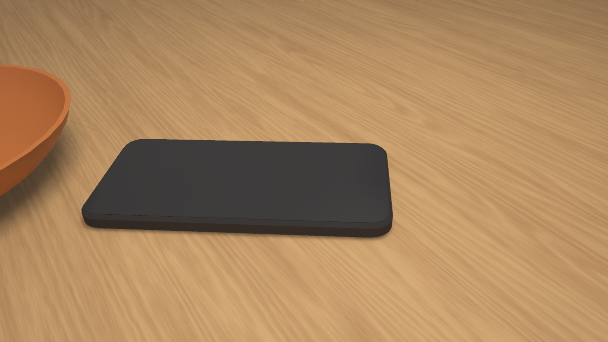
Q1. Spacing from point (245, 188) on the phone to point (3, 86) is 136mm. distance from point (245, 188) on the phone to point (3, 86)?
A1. 136mm

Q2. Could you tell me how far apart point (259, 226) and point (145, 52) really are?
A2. 193mm

